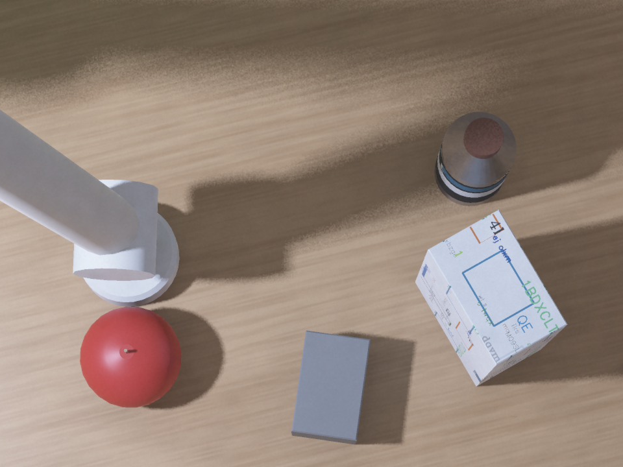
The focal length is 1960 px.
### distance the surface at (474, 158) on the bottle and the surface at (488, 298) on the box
Around 0.13 meters

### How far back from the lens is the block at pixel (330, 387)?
Around 1.57 meters

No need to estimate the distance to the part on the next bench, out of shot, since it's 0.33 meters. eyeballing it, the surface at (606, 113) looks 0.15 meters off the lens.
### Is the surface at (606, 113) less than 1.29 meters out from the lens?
No

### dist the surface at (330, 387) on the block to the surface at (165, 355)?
Around 0.13 meters

